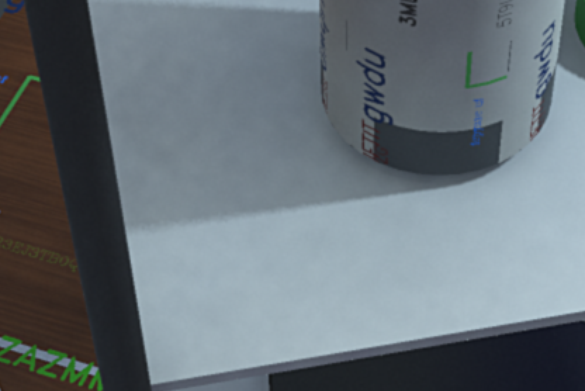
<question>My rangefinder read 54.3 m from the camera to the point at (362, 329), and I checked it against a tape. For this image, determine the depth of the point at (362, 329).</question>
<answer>I think there's been a mix-up: it looks like 54.3 centimetres, not 54.3 m.</answer>
